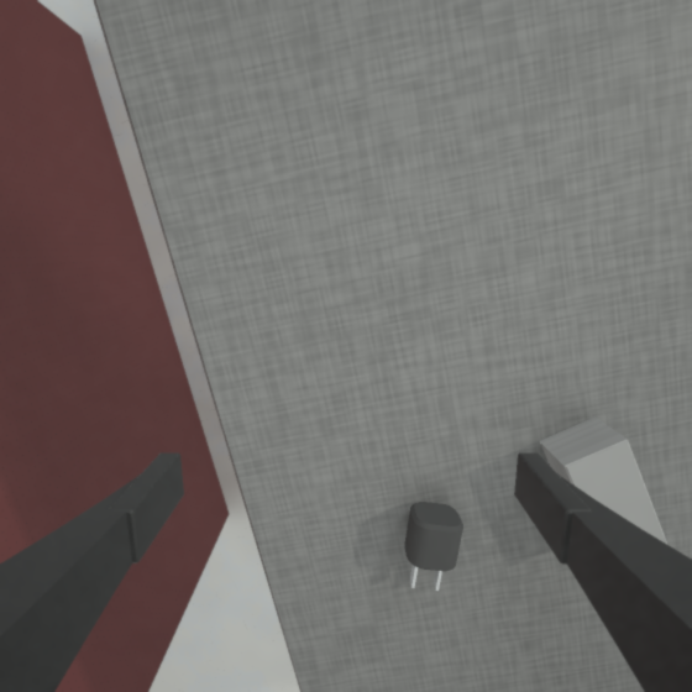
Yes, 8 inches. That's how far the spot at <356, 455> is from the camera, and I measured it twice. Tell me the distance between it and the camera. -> 8 inches
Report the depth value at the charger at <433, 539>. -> about 7 inches
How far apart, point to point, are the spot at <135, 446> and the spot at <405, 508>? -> about 22 inches
